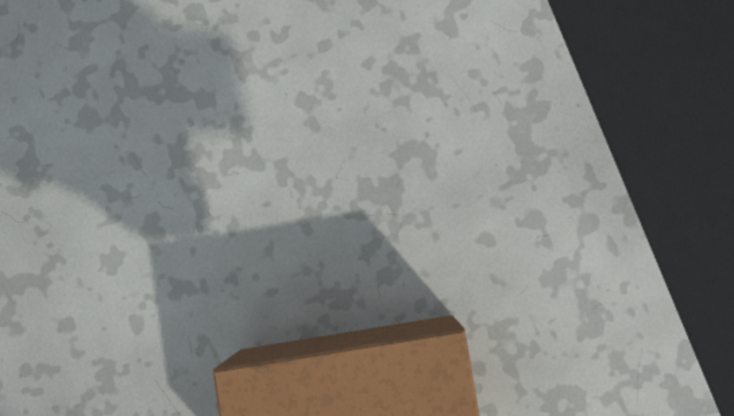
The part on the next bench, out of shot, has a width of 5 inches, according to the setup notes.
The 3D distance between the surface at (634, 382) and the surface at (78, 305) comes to 7 inches.
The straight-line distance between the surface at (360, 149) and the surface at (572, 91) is 2.8 inches.
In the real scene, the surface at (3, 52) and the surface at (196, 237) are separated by 3.5 inches, point to point.
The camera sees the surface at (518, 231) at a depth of 7.8 inches.
